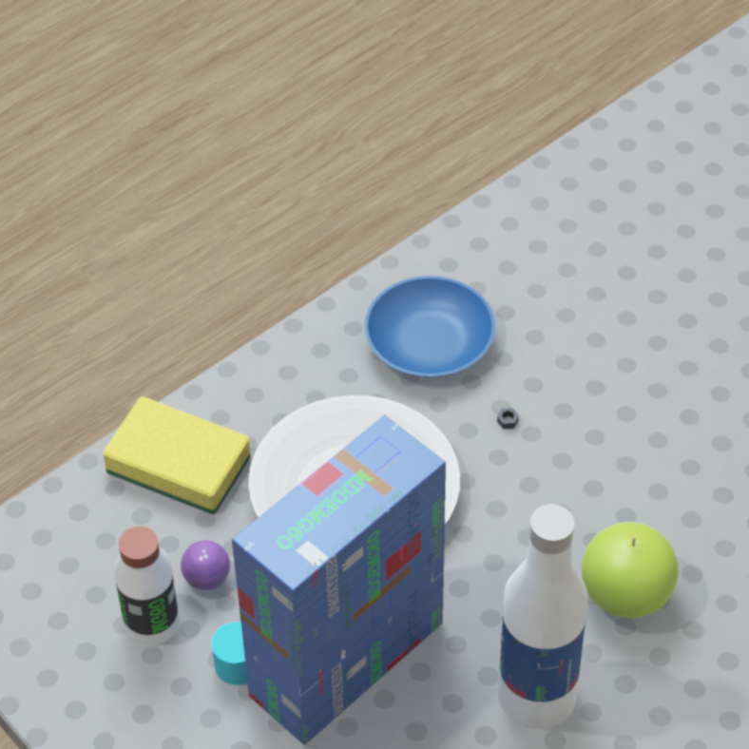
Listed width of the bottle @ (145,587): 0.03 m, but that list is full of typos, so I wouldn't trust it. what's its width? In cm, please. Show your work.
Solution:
Depth ~ 170.2 cm
Opposite edges: (117, 590), (173, 581)
Span in the image = sqrt((173 - 117)**2 + (590 - 581)**2) = 57 px
Focal length ~ 2240 px
Actual span = depth * span in the image / focal length = 170.2 * 57 / 2240 = 4.3 cm
